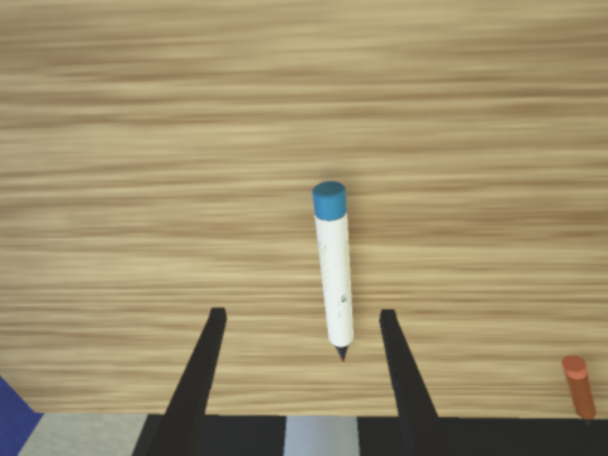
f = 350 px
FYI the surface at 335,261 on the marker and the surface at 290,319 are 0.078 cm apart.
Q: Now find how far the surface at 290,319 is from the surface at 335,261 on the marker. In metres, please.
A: It looks closer to 0.078 m, so I'd double-check that 0.078 cm.
